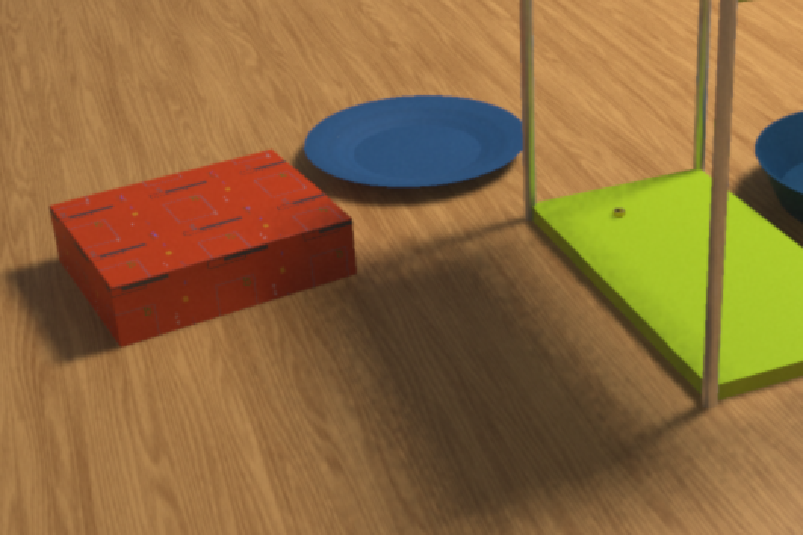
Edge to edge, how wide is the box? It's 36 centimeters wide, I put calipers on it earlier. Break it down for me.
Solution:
Actual size: about 36.0 cm (from the question)
So the width is 36.0 cm.
